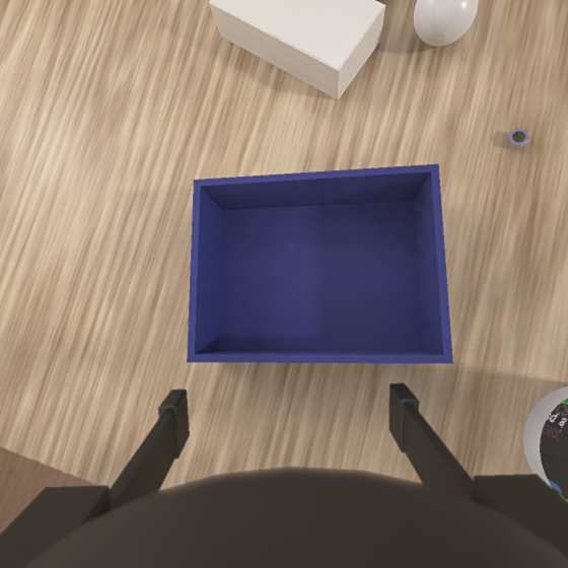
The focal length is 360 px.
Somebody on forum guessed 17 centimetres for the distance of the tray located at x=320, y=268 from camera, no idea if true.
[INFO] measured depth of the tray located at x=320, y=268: 21 centimetres
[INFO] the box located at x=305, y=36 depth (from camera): 21 centimetres
